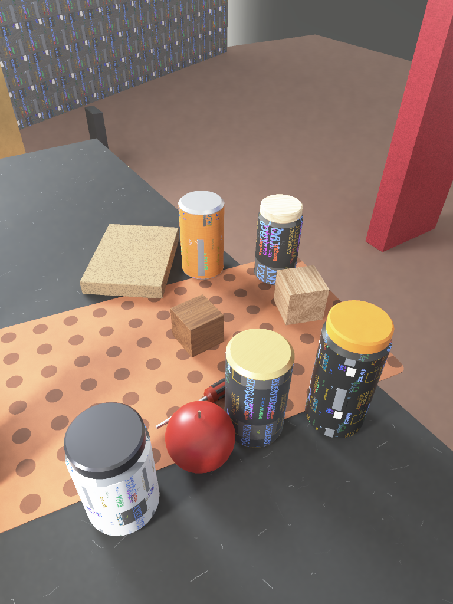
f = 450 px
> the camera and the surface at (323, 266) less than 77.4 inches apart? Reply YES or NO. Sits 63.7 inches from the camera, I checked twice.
YES
